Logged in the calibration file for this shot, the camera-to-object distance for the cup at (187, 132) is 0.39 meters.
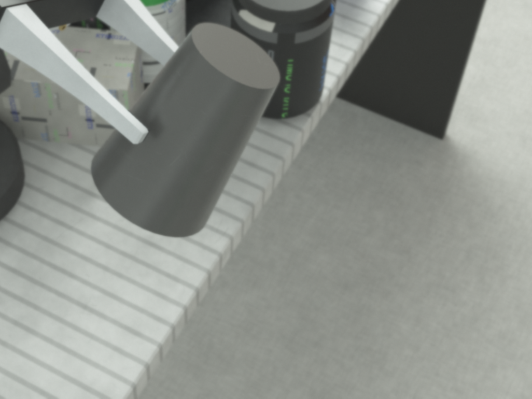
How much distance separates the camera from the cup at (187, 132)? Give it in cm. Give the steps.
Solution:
Depth = 39.0 cm (from the question)
Answer: 39.0 cm
